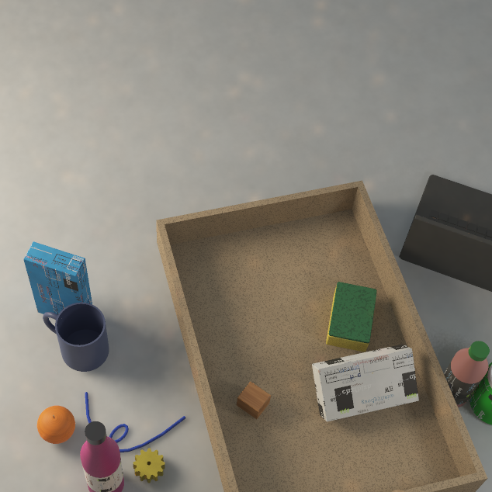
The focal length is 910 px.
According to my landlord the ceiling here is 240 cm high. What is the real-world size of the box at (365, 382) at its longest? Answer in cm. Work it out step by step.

Depth ≈ 152.2 cm
Endpoints: (316, 393), (414, 371)
Span in pixels = √((414 − 316)² + (393 − 371)²) = 100 px
Real span = depth × span in pixels ÷ focal length = 152.2 × 100 ÷ 910 = 16.7 cm
